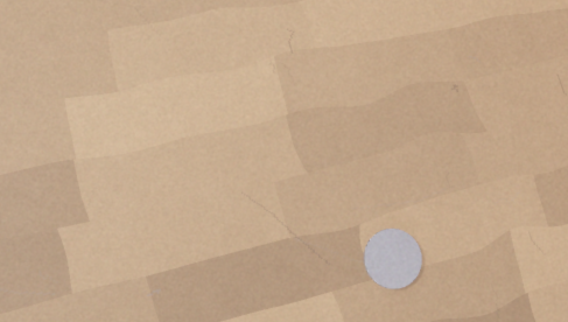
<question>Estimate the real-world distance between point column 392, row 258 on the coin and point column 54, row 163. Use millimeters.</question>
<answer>126 mm</answer>
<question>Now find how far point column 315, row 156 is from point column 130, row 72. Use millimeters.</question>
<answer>76 mm</answer>
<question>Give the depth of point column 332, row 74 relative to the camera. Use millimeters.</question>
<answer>241 mm</answer>
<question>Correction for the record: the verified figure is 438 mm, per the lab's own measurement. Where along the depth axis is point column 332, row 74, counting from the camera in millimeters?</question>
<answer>438 mm</answer>
